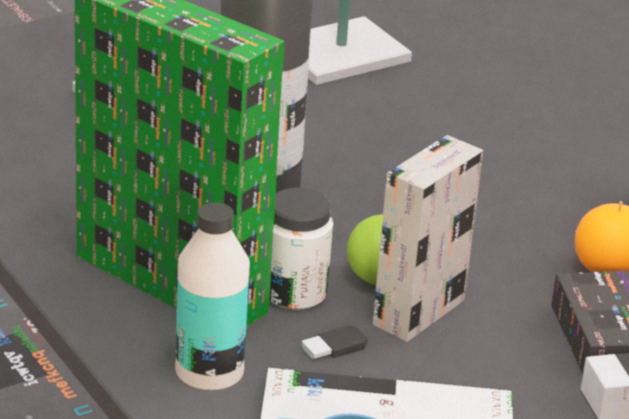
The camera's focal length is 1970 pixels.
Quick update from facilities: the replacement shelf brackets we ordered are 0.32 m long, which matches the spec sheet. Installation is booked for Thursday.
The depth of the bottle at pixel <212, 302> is 1.67 m.
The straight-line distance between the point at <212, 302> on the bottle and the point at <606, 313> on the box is 0.37 m.
